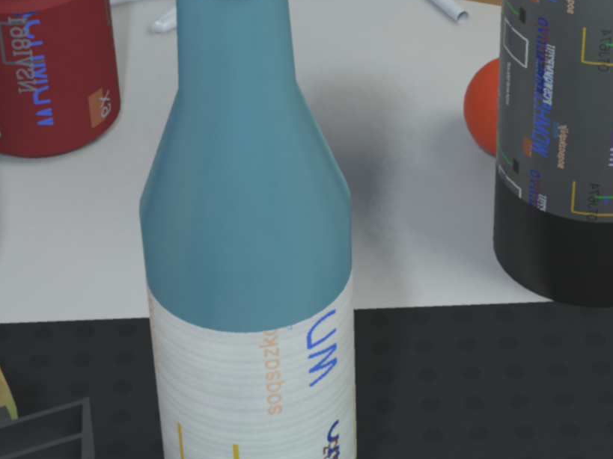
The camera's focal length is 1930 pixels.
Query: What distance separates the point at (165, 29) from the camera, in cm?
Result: Roughly 87.5 cm.
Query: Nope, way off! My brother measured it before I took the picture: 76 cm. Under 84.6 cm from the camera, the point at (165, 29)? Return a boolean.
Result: True
